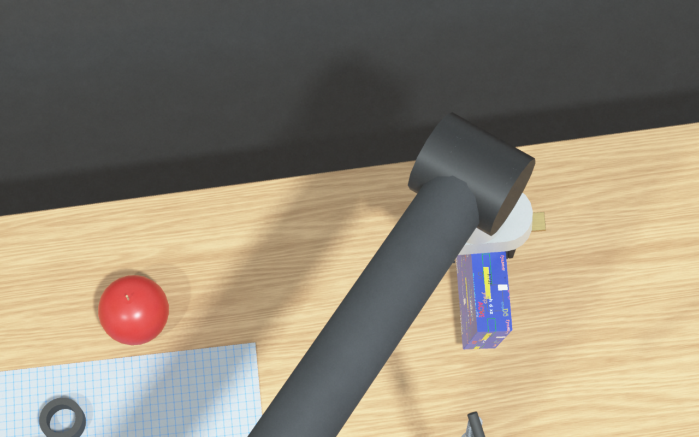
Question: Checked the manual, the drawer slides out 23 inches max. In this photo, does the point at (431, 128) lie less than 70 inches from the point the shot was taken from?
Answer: no

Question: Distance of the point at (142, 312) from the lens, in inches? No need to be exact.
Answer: 61

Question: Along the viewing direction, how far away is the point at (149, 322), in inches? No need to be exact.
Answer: 61

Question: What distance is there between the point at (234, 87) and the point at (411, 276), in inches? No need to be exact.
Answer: 32

